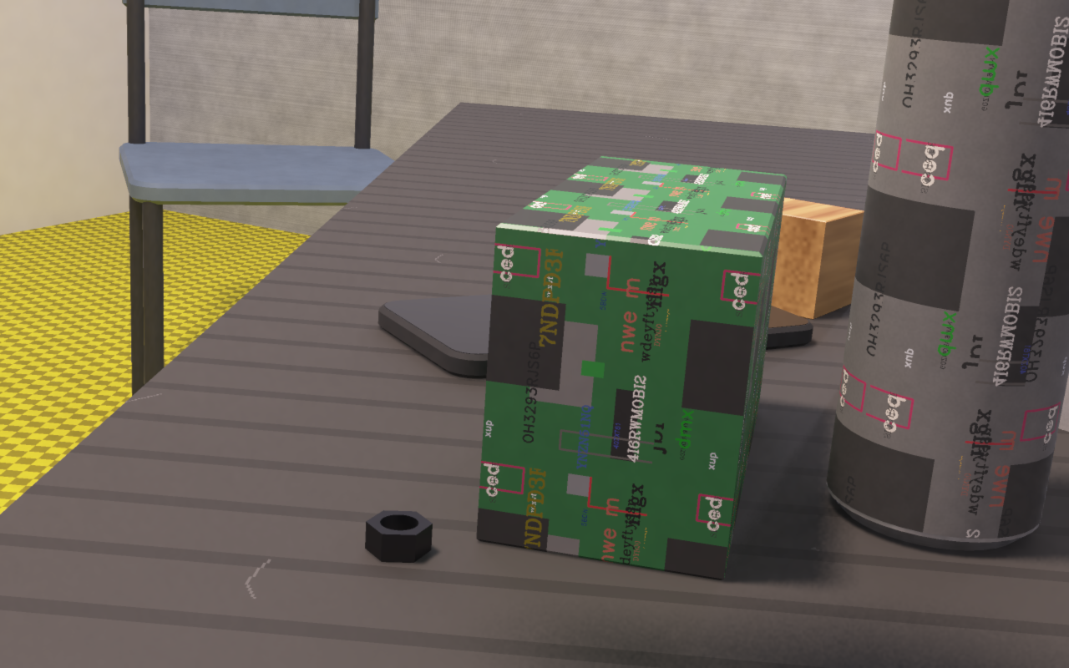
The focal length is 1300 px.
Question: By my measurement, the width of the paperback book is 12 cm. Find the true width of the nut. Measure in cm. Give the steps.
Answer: Depth: about 28.7 cm
Endpoints: (366, 535), (431, 537)
Apparent size = sqrt((431 - 366)^2 + (537 - 535)^2) = 65 px
Real size = depth * apparent size / focal length = 28.7 * 65 / 1300 = 1.4 cm
